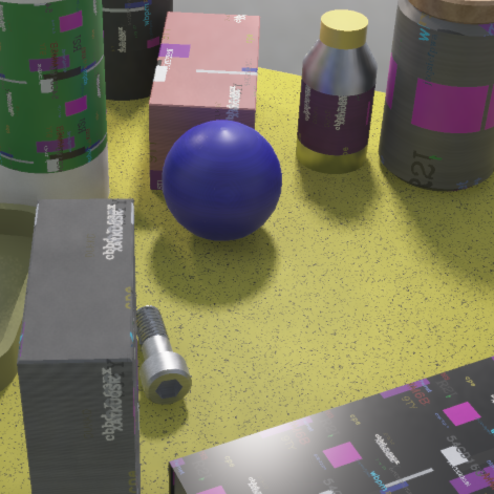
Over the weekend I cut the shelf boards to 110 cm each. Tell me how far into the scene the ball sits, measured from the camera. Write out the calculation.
True size: about 7.1 cm
Opposite edges: (162, 180), (281, 180)
Size in pixels = 281 - 162 = 119 px
Focal length: about 1120 px
Distance = focal length * true size / size in pixels = 1120 * 7.1 / 119 = 66.8 cm
